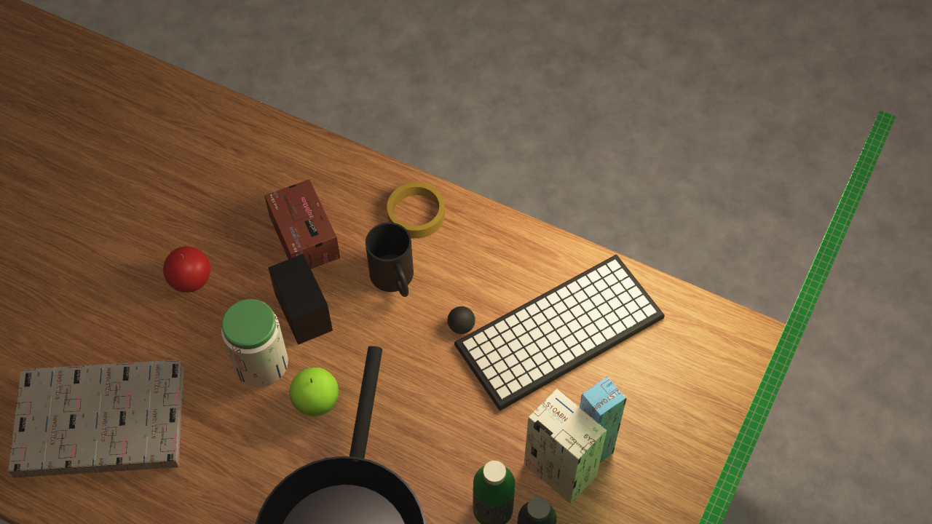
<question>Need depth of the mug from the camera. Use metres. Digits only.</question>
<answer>2.03</answer>
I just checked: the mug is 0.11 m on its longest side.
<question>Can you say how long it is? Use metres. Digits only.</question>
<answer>0.11</answer>
